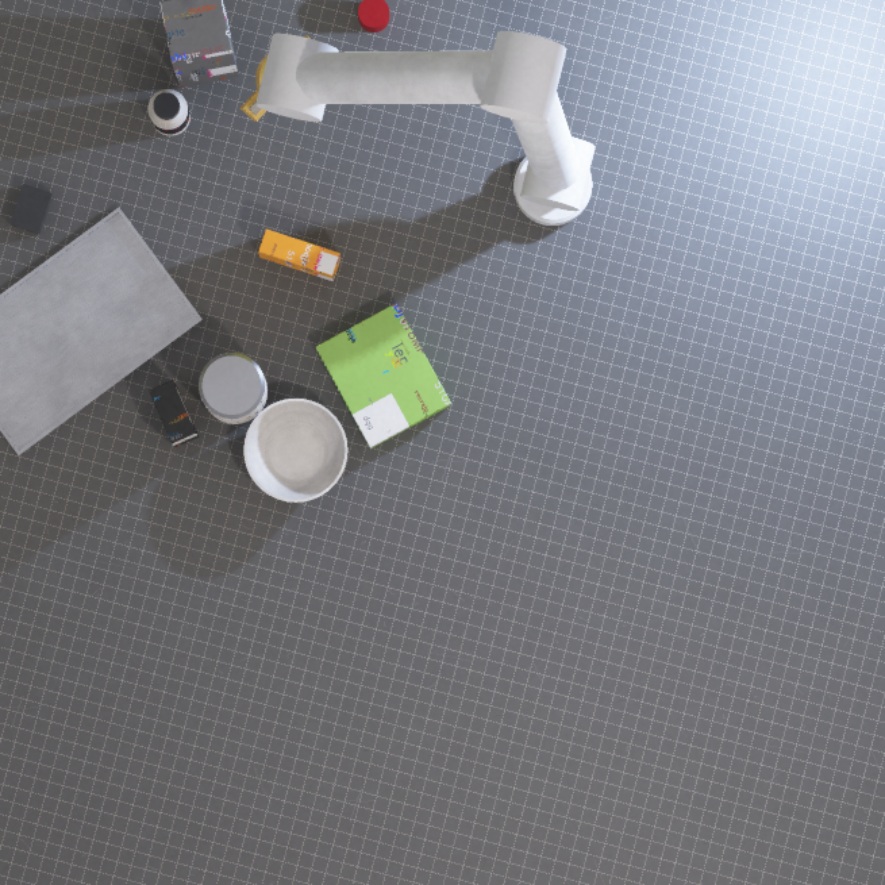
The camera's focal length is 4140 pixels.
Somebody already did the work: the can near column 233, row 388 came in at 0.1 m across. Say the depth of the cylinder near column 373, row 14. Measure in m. The depth of the cylinder near column 373, row 14 is 6.04 m.
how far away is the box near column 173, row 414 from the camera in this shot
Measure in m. Relative to the camera, the box near column 173, row 414 sits at a depth of 5.92 m.
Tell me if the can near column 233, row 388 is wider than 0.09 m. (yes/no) Yes.
